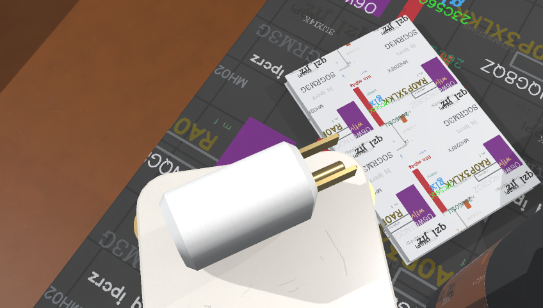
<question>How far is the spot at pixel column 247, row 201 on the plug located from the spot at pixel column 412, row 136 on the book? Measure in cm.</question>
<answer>The direct distance between the spot at pixel column 247, row 201 on the plug and the spot at pixel column 412, row 136 on the book works out to 38 cm.</answer>
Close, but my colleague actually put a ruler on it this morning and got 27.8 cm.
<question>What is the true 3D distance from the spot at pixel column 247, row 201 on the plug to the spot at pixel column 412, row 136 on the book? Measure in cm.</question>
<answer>A string stretched from the spot at pixel column 247, row 201 on the plug to the spot at pixel column 412, row 136 on the book would measure 27.8 cm.</answer>
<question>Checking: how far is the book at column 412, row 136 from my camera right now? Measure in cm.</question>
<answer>The camera is separated from the book at column 412, row 136 by 39.7 cm.</answer>
